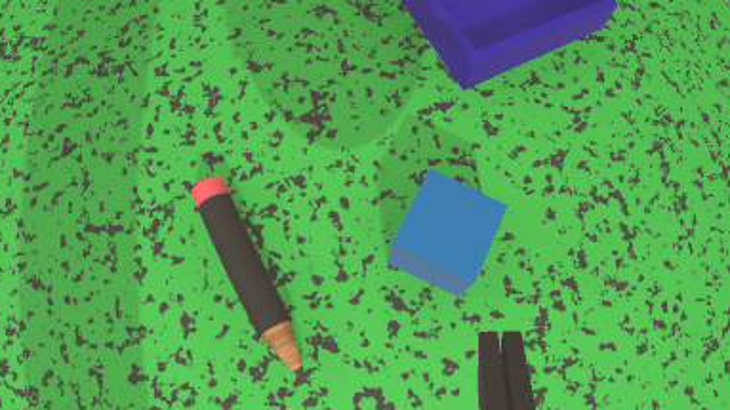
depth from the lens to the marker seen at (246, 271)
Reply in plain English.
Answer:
I'd estimate 213 mm.
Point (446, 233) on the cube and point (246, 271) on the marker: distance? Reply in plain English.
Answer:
Straight line: 82 mm.
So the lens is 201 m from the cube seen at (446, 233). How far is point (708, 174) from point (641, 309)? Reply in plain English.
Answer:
I get 92 mm.
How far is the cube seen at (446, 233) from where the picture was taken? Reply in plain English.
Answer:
About 201 mm, going by the photo. Is 201 m a typo?
